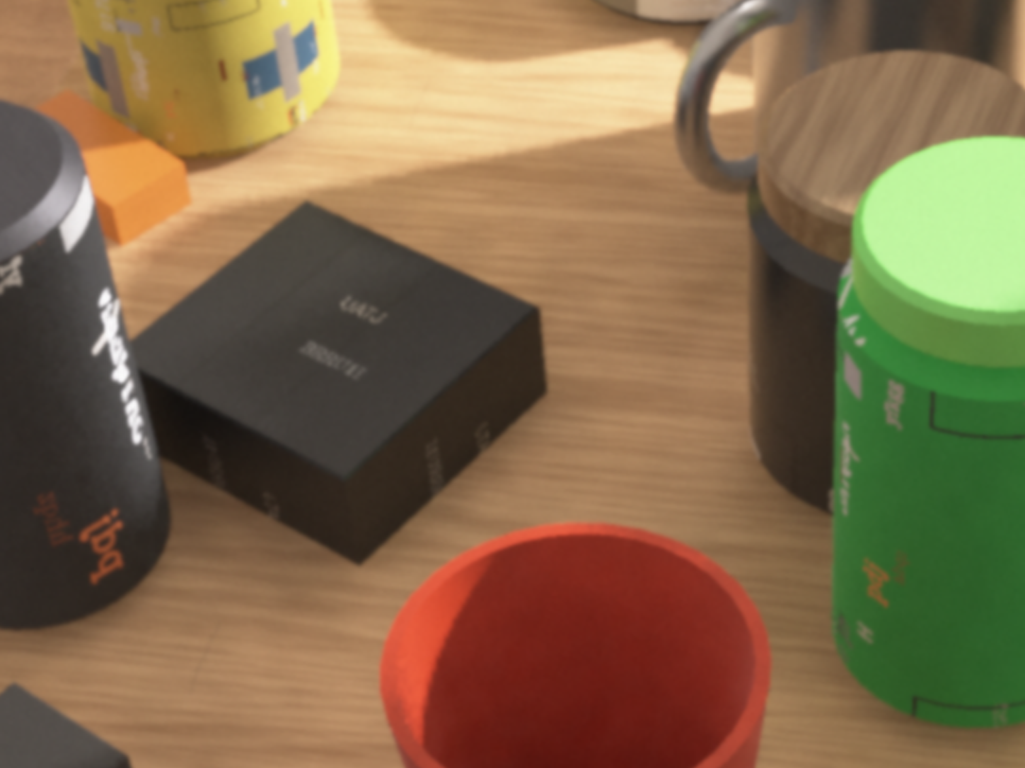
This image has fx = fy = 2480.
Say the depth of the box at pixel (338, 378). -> 25 in.
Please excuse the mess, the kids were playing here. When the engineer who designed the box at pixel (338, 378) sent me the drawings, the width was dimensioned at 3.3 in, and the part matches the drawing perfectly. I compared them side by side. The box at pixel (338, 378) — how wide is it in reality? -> 3.3 in.
